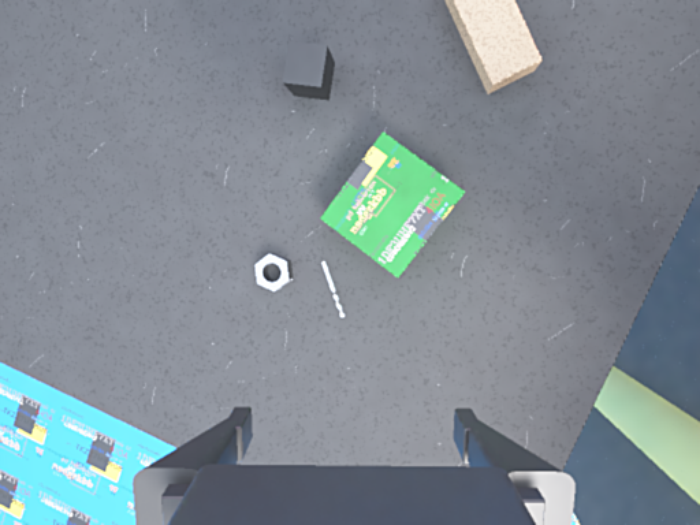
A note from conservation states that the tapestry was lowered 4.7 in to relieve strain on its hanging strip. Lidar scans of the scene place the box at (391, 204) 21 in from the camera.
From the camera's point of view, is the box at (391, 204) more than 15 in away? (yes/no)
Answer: yes
